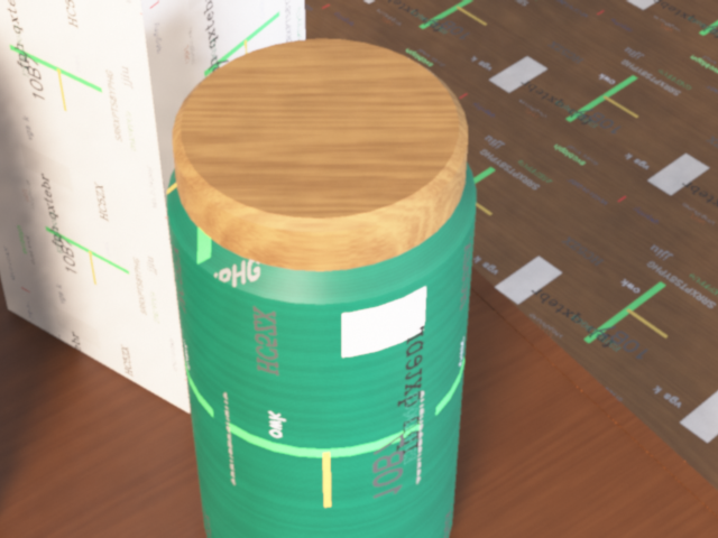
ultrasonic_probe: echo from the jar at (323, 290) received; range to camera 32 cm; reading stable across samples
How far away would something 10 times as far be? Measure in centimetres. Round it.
It works out to 320 cm.
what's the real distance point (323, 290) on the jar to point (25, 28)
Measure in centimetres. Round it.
It comes to 12 cm.
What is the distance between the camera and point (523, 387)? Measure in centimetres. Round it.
The depth is 47 cm.
